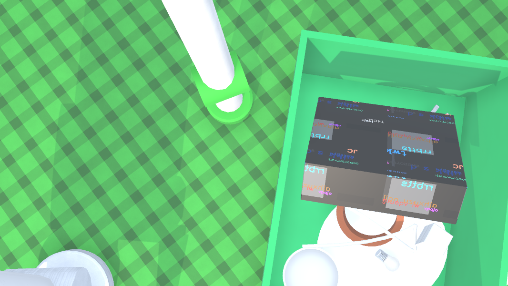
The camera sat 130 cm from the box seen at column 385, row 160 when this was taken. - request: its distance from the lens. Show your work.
Depth: about 130.0 cm, as given
There's nothing to calculate: the depth is 130.0 cm.
